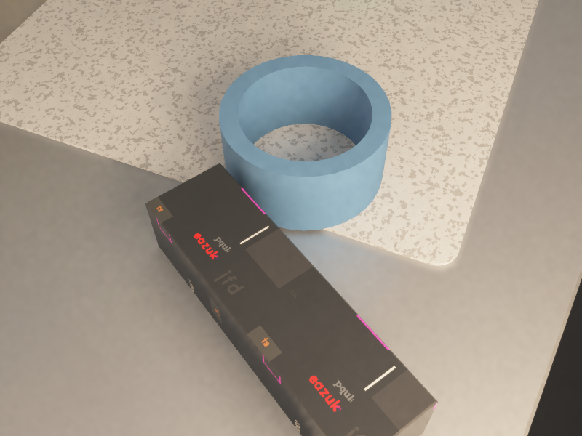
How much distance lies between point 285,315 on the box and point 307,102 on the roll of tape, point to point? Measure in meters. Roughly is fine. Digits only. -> 0.16
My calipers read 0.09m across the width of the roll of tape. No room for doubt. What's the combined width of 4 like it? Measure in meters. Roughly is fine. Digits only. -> 0.36
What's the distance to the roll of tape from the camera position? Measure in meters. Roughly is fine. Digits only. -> 0.4
